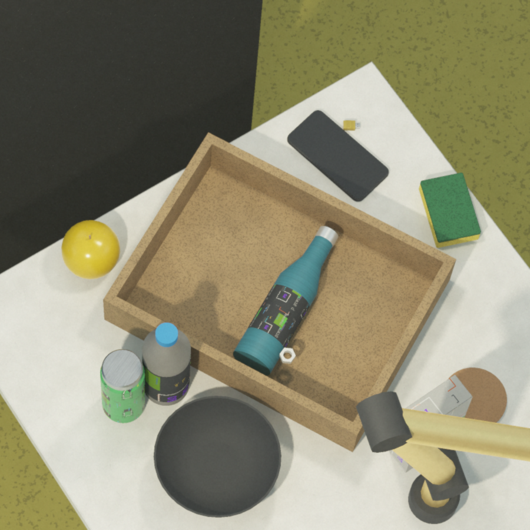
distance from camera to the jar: 2.91 m.
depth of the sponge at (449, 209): 3.14 m.
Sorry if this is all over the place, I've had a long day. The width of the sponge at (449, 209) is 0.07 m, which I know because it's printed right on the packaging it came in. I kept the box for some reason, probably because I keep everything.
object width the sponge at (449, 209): 0.07 m.
